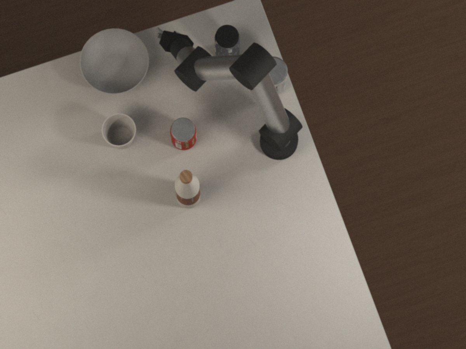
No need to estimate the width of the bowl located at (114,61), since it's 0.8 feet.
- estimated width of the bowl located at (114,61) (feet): 0.8
